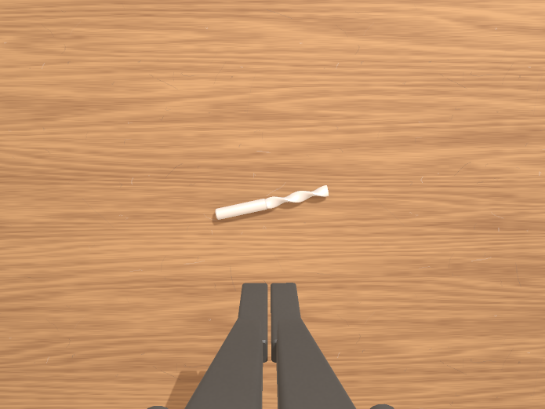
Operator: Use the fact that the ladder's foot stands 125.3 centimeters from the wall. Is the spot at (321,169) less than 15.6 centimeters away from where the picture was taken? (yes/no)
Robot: no
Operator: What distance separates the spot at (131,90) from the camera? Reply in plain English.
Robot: That's 18.9 centimeters.
